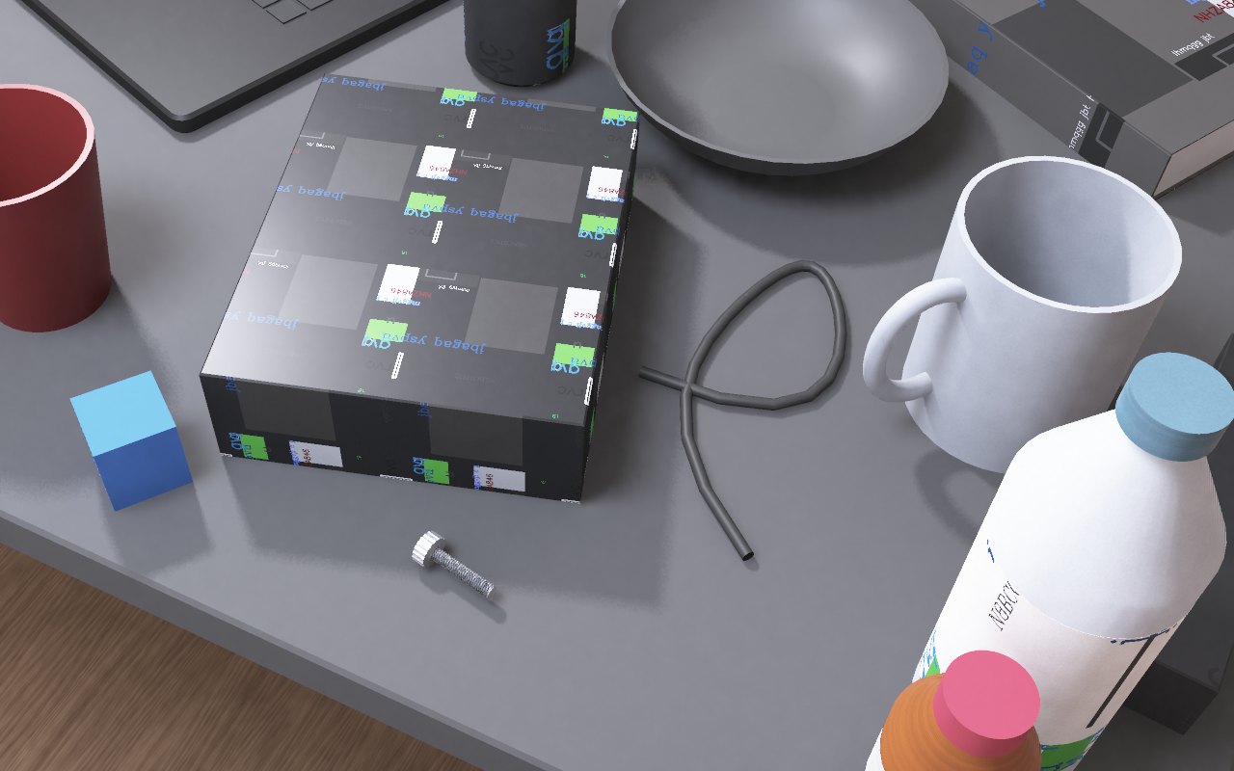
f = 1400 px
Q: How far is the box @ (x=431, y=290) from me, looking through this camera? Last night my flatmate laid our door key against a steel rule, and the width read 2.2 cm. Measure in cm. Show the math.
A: Actual size ~ 16.0 cm
Edges: (247, 259), (613, 308)
Size in pixels = sqrt((613 - 247)**2 + (308 - 259)**2) = 369 px
Distance from the camera = focal length * actual size / size in pixels = 1400 * 16.0 / 369 = 60.7 cm
